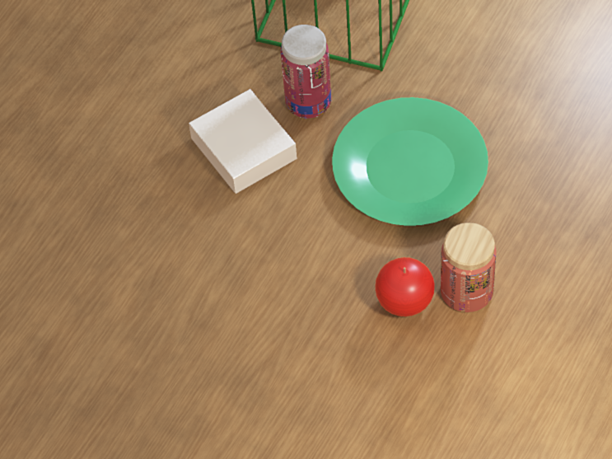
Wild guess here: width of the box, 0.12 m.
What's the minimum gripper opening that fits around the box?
0.1 m.
